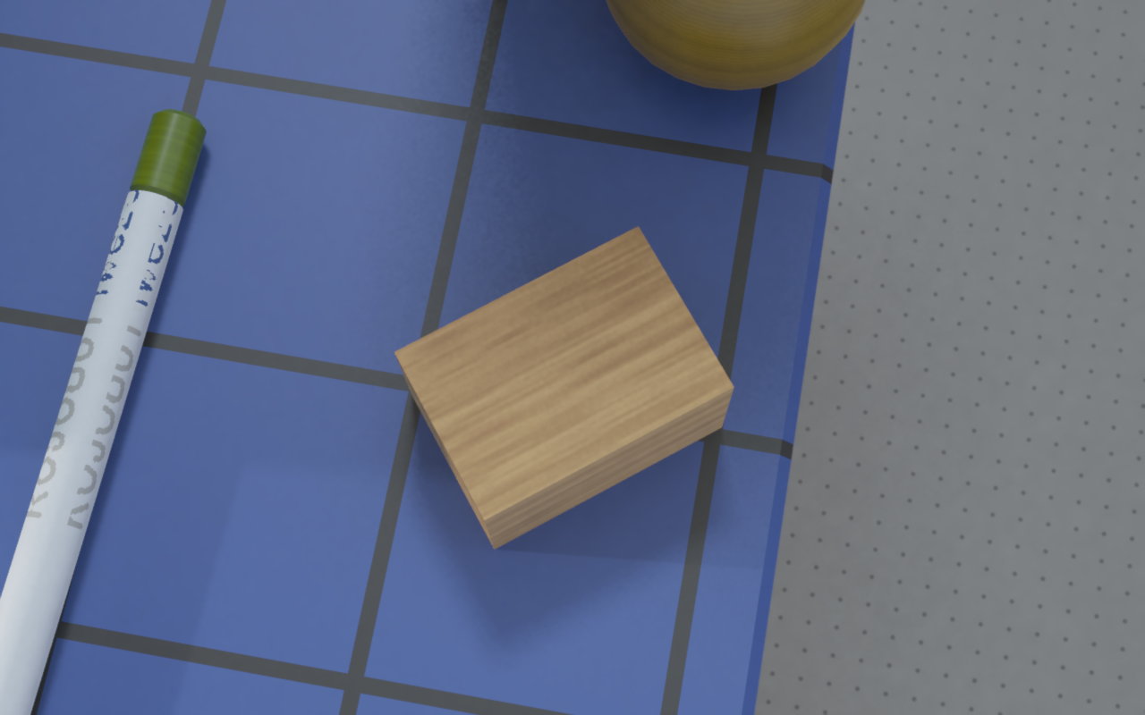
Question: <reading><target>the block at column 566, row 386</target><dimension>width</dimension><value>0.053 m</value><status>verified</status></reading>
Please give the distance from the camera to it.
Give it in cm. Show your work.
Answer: Real size = 5.3 cm (from the question)
Edges: (442, 451), (692, 318)
Size in pixels = √((692 − 442)² + (451 − 318)²) = 283 px
Focal length ≈ 1650 px
Distance = focal length × real size ÷ size in pixels = 1650 × 5.3 ÷ 283 = 30.9 cm
